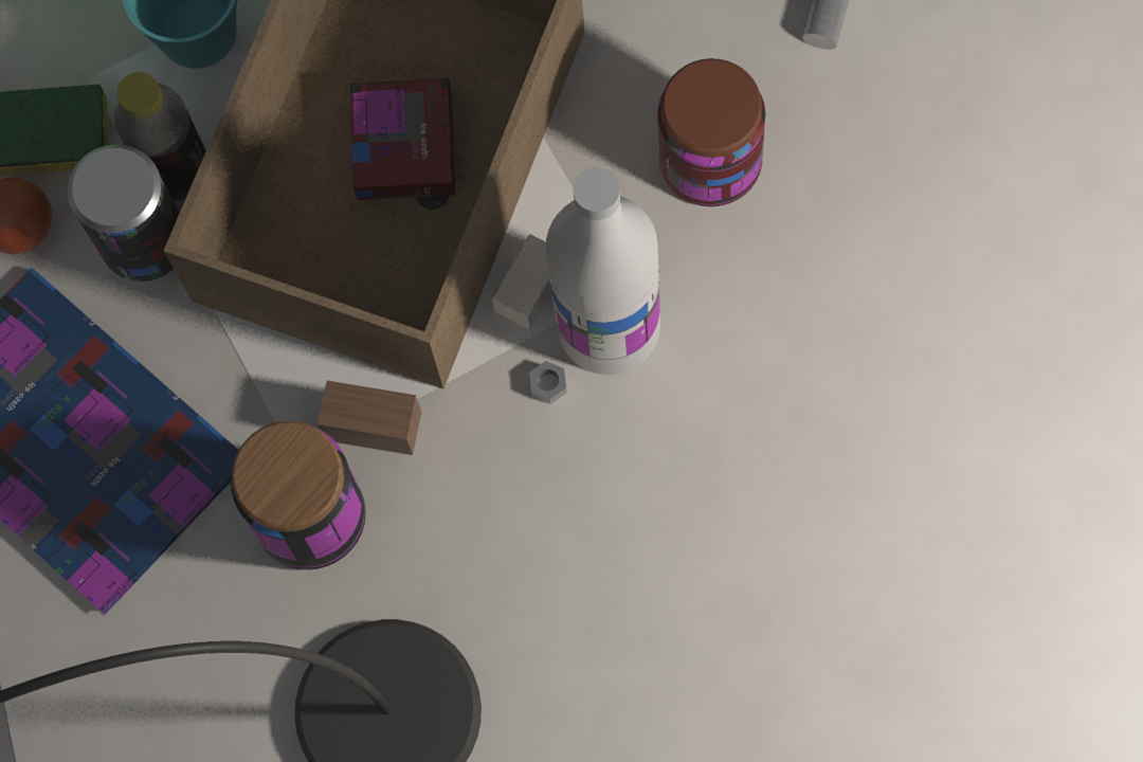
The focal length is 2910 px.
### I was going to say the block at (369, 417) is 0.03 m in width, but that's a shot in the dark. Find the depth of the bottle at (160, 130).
2.06 m

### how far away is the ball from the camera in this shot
2.12 m

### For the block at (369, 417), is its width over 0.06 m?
No

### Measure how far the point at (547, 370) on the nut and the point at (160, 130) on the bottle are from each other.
0.33 m

